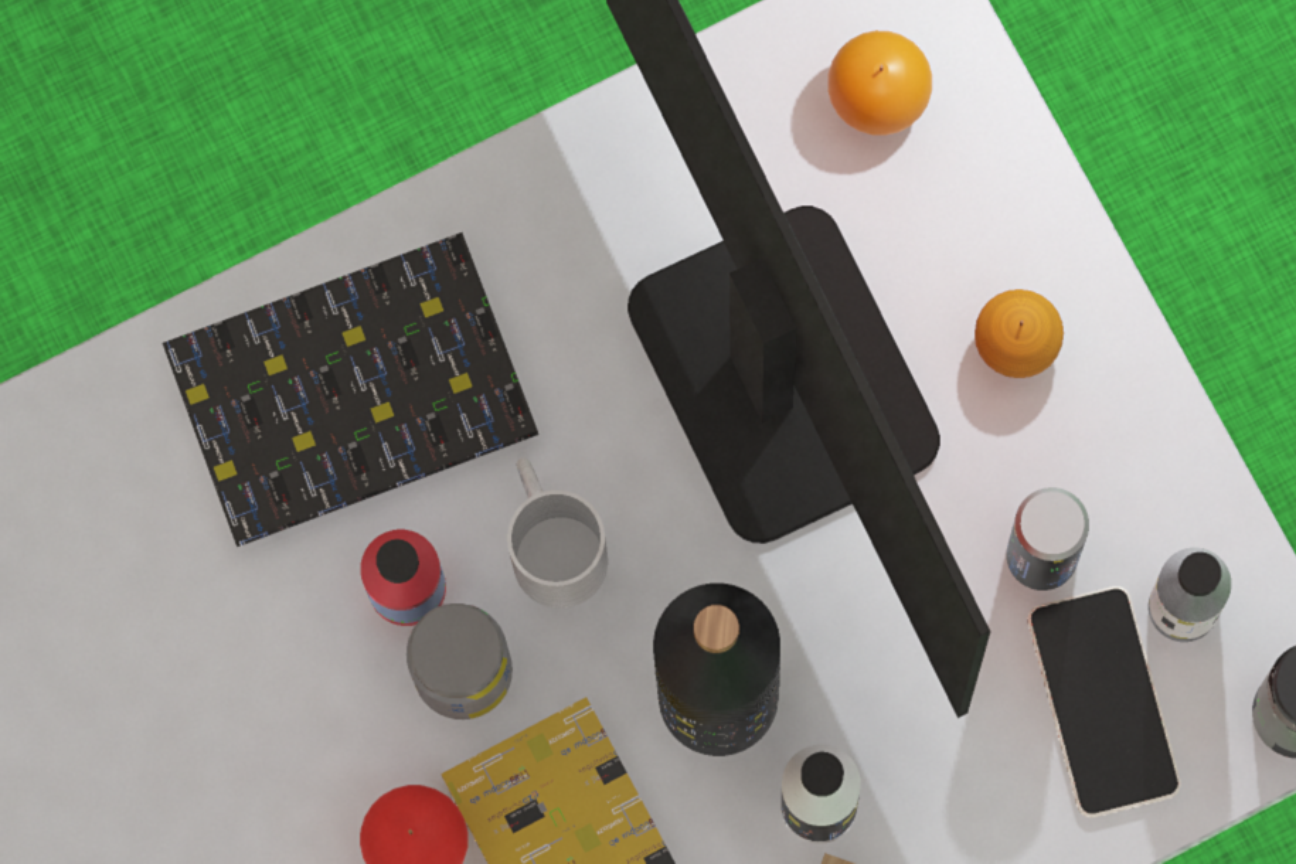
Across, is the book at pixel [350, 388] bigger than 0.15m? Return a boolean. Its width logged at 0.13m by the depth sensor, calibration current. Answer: False.
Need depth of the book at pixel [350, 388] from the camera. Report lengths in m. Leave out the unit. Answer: 3.11
